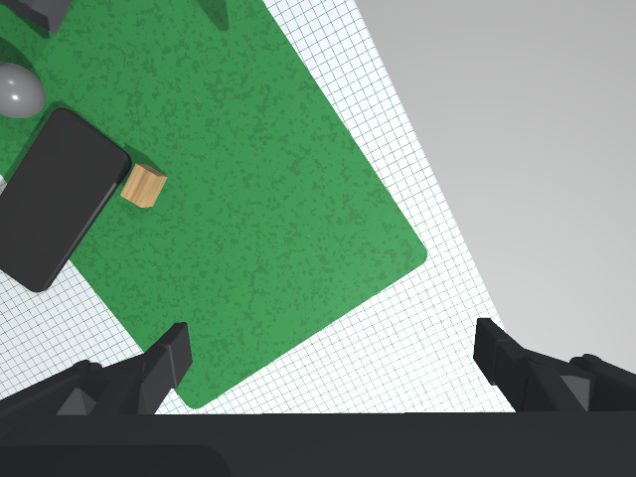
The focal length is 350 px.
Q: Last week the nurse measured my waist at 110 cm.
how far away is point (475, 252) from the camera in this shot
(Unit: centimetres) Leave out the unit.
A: 98.8
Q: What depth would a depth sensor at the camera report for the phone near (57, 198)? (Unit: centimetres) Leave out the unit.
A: 29.4
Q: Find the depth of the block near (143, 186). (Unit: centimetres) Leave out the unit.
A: 28.1
